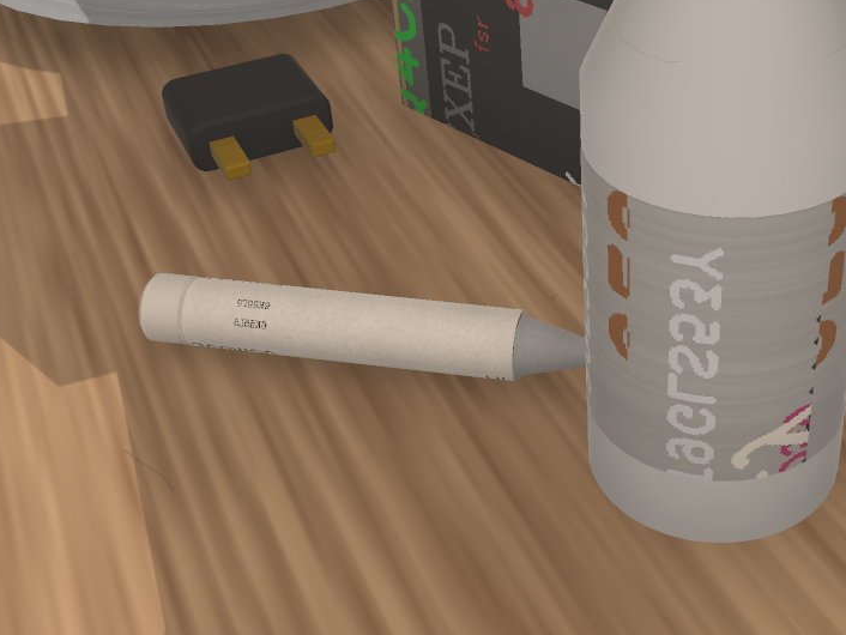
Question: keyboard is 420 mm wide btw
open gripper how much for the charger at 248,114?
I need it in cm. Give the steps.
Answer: Depth: about 33.1 cm
Endpoints: (177, 135), (326, 98)
Size in pixels = sqrt((326 - 177)^2 + (135 - 98)^2) = 154 px
Focal length: about 1280 px
Actual size = depth * size in pixels / focal length = 33.1 * 154 / 1280 = 4.0 cm
